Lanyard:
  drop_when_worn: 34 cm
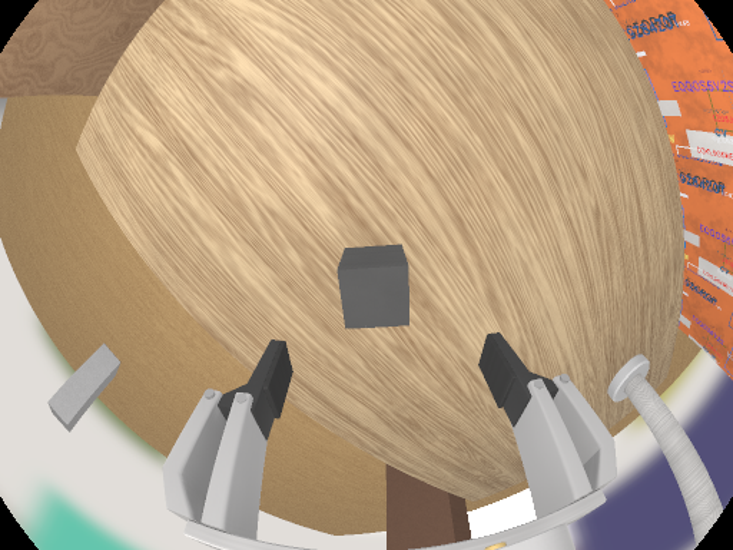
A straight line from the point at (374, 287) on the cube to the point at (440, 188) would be 9 cm long.
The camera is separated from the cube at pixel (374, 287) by 16 cm.
